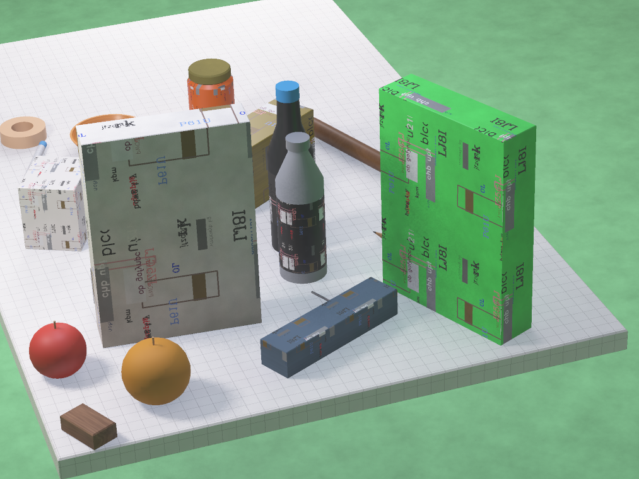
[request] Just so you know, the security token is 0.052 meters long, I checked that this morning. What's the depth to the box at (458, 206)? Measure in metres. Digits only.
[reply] 2.34
